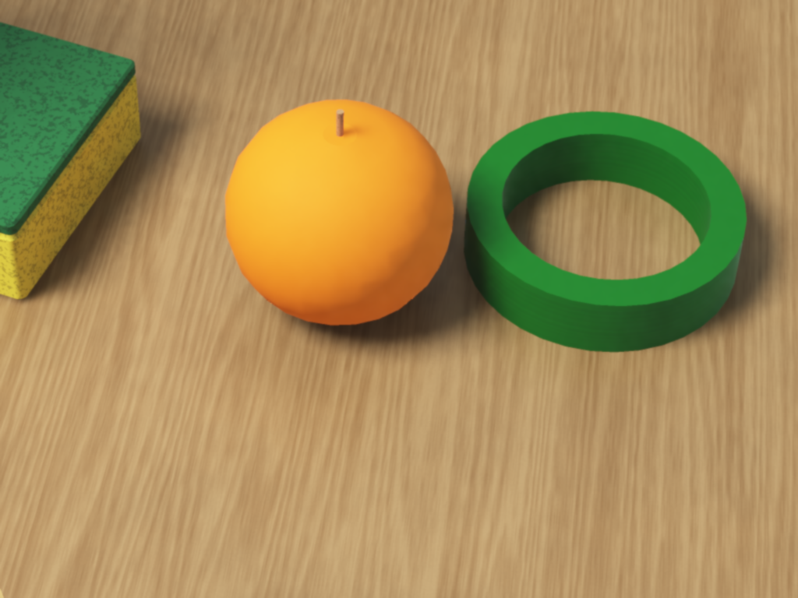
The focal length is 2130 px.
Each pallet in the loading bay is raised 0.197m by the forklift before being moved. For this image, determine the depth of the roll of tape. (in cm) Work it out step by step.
Actual span: about 9.9 cm
Opposite edges: (466, 208), (739, 254)
Span in the image = sqrt((739 - 466)^2 + (254 - 208)^2) = 277 px
Distance from the camera = focal length * actual span / span in the image = 2130 * 9.9 / 277 = 76.1 cm
